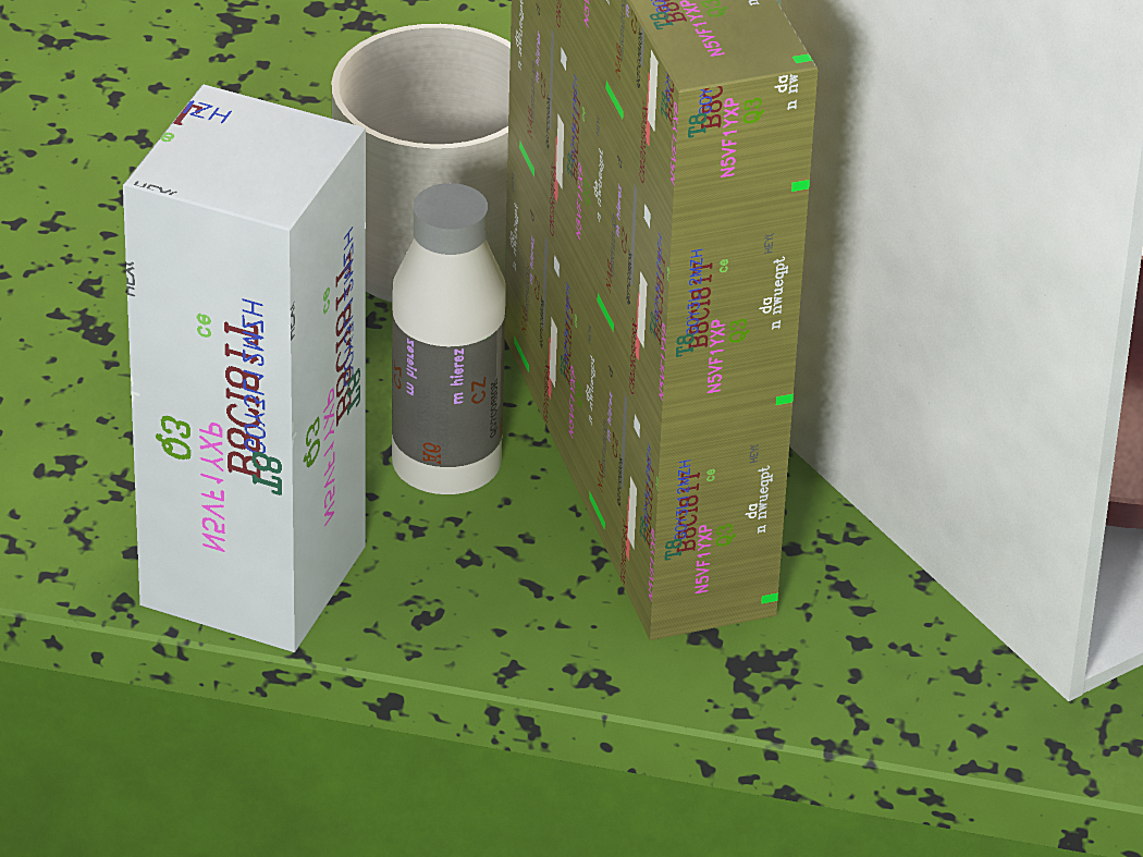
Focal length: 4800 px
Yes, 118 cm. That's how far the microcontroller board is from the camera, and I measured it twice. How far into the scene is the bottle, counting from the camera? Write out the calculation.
Actual size: about 4.6 cm
Edge pixels: (392, 337), (505, 339)
Apparent size = sqrt((505 - 392)^2 + (339 - 337)^2) = 113 px
Depth = focal length * actual size / apparent size = 4800 * 4.6 / 113 = 195.4 cm
